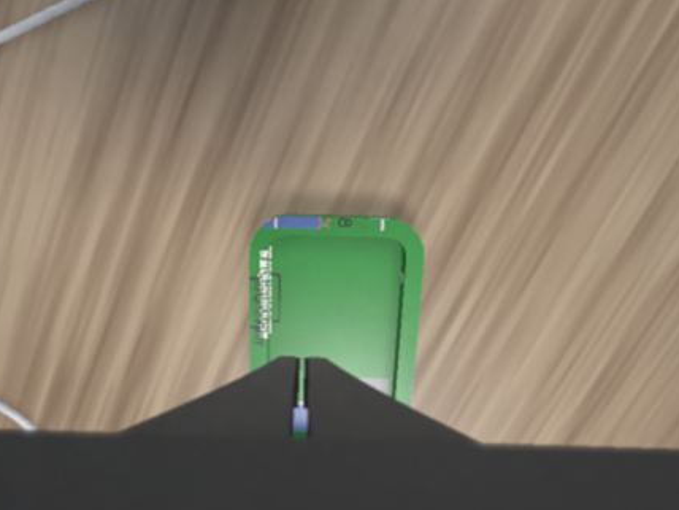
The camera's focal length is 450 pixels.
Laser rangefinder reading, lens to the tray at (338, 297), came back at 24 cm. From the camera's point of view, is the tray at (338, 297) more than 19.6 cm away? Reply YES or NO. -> YES.
